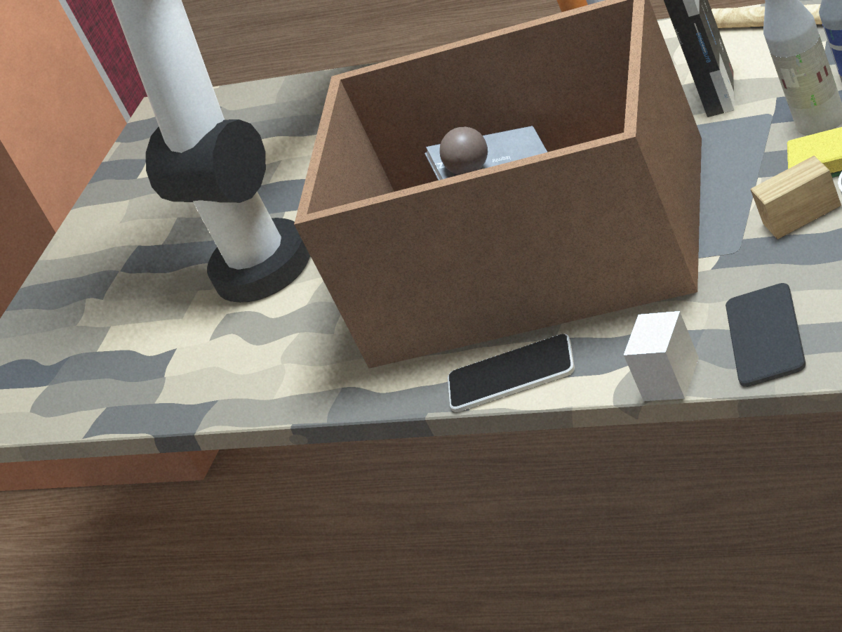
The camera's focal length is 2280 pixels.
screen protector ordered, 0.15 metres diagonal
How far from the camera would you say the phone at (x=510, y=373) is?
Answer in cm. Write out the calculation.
True size: about 14.6 cm
Endpoints: (449, 393), (572, 352)
Apparent size = sqrt((572 - 449)^2 + (393 - 352)^2) = 130 px
Distance = focal length * true size / apparent size = 2280 * 14.6 / 130 = 256.1 cm
